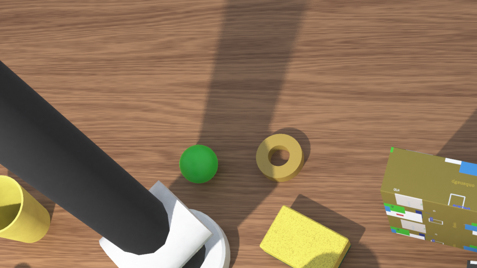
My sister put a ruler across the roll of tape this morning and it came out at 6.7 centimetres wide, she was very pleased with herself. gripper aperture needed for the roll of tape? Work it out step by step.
Physical span = 6.7 cm (from the question)
There's nothing to calculate: the width is 6.7 cm.
